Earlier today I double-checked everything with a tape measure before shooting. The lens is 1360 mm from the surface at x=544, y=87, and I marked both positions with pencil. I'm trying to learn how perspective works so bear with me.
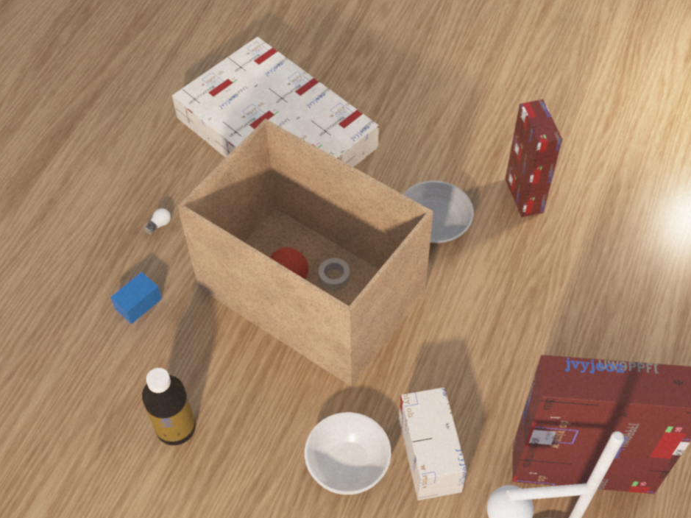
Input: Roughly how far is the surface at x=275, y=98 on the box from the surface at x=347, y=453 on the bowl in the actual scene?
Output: 485 mm
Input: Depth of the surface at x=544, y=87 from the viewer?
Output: 1360 mm
